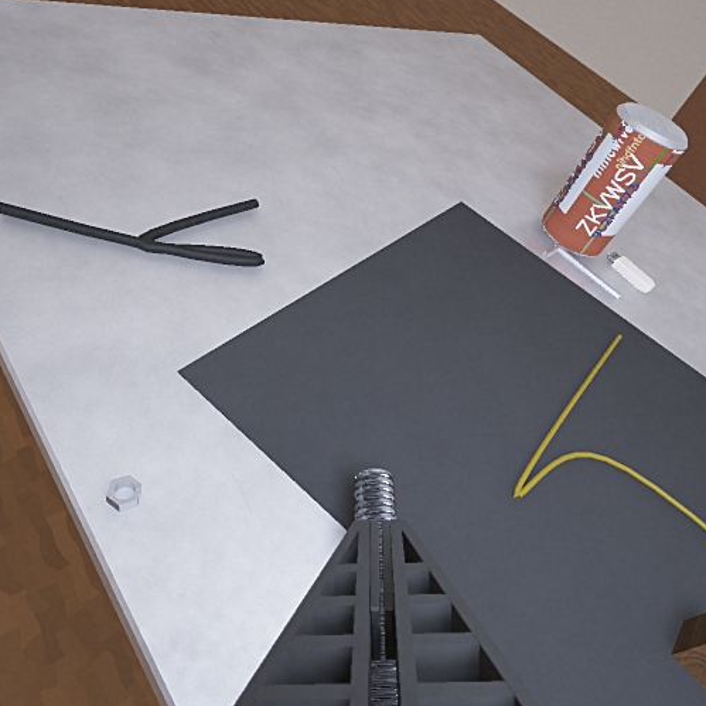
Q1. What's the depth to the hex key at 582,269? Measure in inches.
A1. 19.3 inches.

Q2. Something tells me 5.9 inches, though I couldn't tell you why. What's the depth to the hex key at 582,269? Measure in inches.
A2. 19.3 inches.

